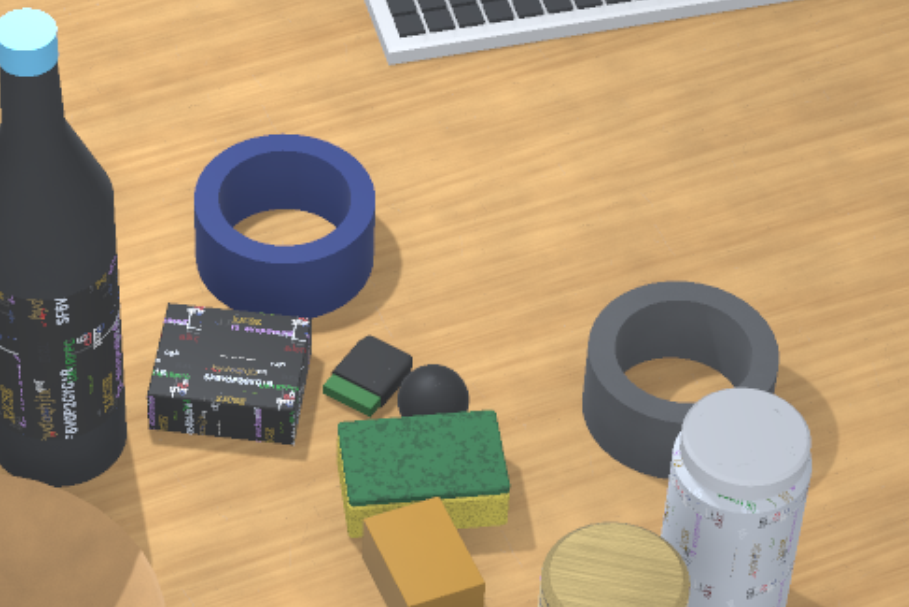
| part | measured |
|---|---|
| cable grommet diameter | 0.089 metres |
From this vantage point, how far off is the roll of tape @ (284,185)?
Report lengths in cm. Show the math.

True size ≈ 10.1 cm
Edge pixels: (195, 225), (374, 225)
Size in pixels = 374 − 195 = 179 px
Focal length ≈ 3240 px
Depth = focal length × true size / size in pixels = 3240 × 10.1 / 179 = 182.8 cm
